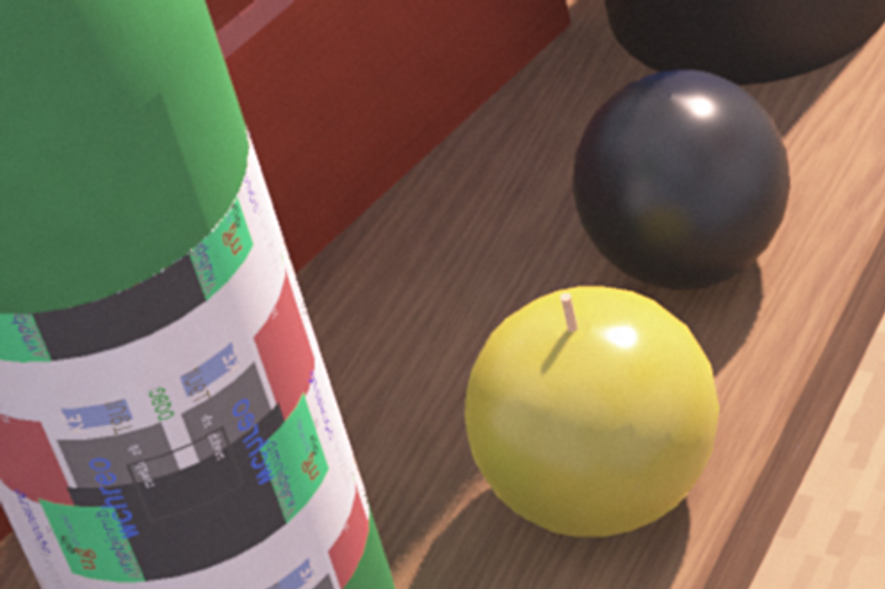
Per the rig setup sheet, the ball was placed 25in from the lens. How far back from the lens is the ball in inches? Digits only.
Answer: 25
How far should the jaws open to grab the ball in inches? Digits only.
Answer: 2
